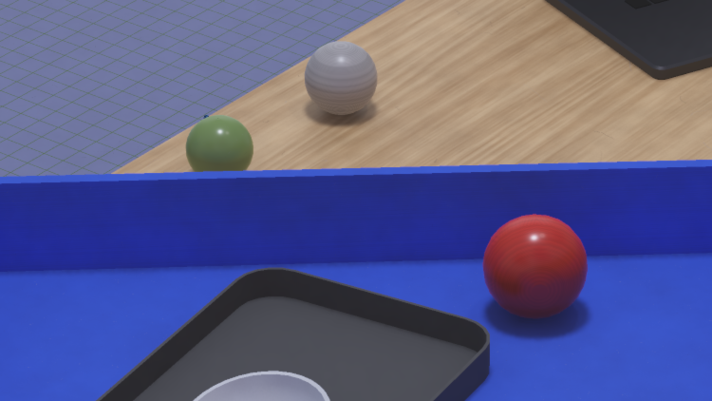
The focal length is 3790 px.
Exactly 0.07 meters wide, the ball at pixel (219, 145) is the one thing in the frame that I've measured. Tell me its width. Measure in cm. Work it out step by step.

Real size ≈ 7.0 cm (your figure)
So the width is 7.0 cm.
